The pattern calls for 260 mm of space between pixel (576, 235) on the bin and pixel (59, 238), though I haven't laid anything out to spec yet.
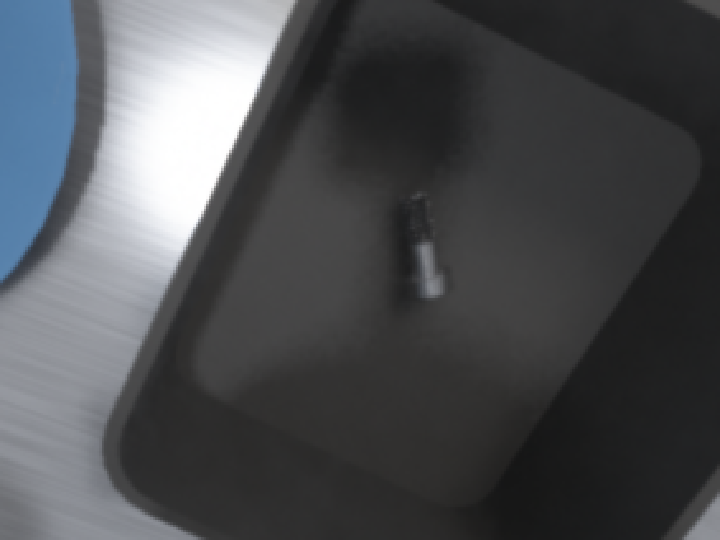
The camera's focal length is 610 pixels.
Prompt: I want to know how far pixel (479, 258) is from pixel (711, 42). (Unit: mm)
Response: 71 mm.

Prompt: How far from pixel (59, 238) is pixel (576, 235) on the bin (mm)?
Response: 142 mm.

